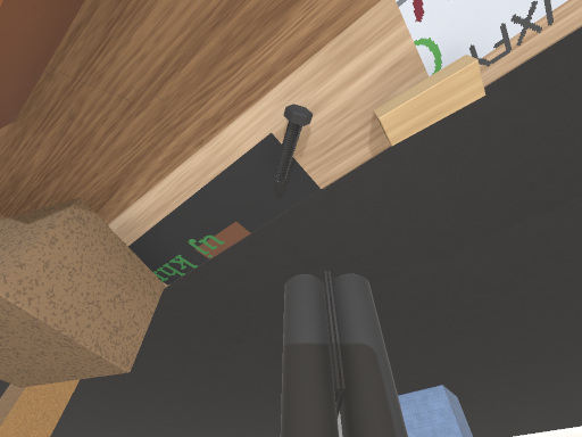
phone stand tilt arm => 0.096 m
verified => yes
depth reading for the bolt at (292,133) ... 0.146 m
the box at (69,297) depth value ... 0.161 m
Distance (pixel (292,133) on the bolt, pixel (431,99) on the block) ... 0.068 m
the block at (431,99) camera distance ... 0.133 m
